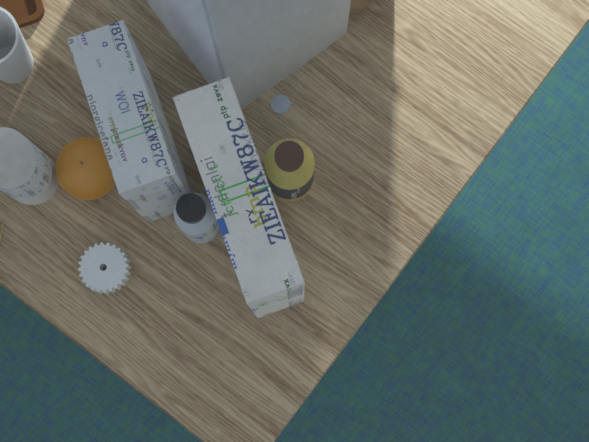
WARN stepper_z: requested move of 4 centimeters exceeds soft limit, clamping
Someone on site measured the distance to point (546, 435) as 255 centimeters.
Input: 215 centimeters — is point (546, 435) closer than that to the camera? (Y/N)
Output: N
